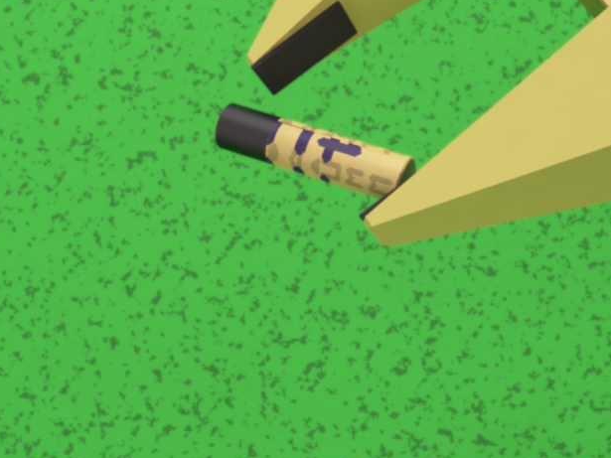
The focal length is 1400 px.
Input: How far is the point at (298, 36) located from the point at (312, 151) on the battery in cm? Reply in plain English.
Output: Straight-line distance, the point at (312, 151) on the battery to the point at (298, 36): 2.6 cm.
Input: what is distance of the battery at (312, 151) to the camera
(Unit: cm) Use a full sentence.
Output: The scene depth at the battery at (312, 151) is 29.7 cm.
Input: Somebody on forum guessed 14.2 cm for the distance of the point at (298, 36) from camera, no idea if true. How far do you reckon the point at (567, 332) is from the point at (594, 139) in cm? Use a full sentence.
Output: Taking depth into account, the point at (567, 332) and the point at (594, 139) are 24.2 cm apart.
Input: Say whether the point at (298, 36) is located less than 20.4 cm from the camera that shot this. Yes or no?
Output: no
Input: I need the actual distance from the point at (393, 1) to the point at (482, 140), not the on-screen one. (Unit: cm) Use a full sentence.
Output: Measured in 3D, the distance from the point at (393, 1) to the point at (482, 140) is 5.3 cm.
